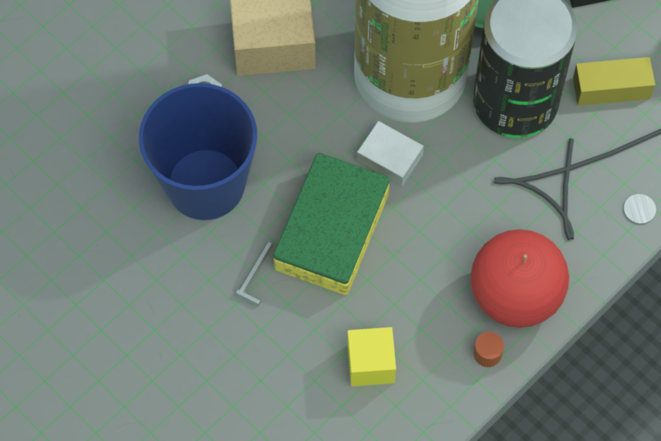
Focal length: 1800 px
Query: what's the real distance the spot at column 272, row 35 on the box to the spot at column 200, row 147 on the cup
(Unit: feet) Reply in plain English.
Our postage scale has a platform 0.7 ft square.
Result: Straight-line distance, the spot at column 272, row 35 on the box to the spot at column 200, row 147 on the cup: 0.3 ft.
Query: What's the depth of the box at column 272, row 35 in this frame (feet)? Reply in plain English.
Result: Along the camera's viewing axis, the box at column 272, row 35 is 4.5 ft out.
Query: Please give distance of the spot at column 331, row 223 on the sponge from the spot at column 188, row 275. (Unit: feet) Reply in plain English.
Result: The distance from the spot at column 331, row 223 on the sponge to the spot at column 188, row 275 is 0.4 ft.
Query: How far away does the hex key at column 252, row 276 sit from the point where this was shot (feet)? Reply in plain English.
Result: The scene depth at the hex key at column 252, row 276 is 4.4 ft.
